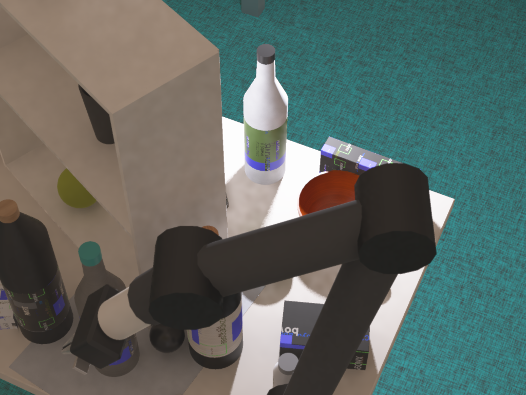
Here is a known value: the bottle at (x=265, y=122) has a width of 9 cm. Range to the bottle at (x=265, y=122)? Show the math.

Physical size ≈ 9.0 cm (your figure)
Edges: (243, 114), (287, 114)
Size in pixels = 287 - 243 = 44 px
Focal length ≈ 950 px
Depth = focal length × physical size / size in pixels = 950 × 9.0 / 44 = 194.3 cm
